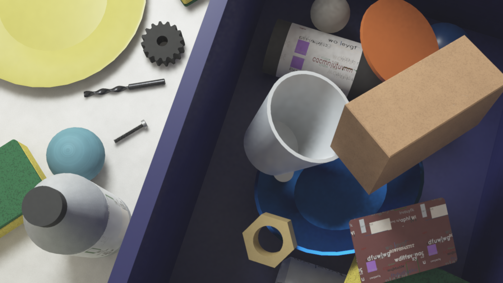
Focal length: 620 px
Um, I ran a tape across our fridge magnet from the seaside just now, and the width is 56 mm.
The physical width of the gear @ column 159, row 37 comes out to 44 mm.
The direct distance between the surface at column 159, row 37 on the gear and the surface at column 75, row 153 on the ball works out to 156 mm.
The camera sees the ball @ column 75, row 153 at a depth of 590 mm.
